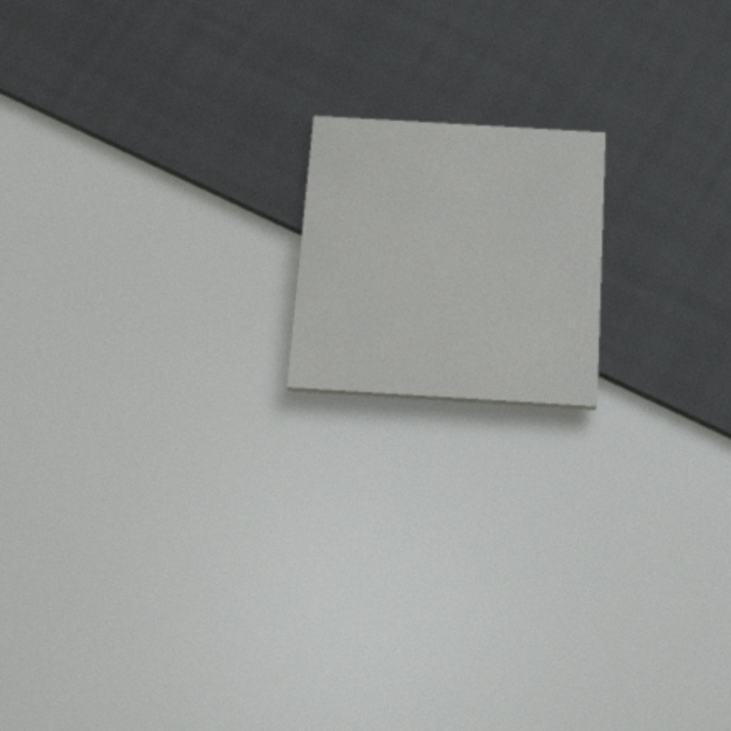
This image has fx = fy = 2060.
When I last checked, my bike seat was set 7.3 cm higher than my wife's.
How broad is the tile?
5.6 cm
